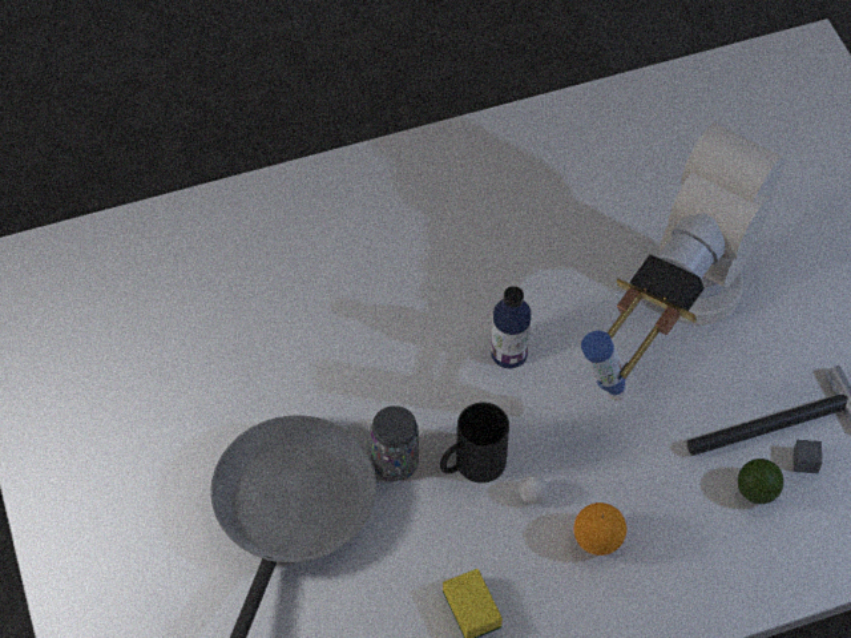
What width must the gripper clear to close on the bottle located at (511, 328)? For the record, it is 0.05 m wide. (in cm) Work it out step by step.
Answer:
Physical size ≈ 5.0 cm (from the question)
There's nothing to calculate: the width is 5.0 cm.
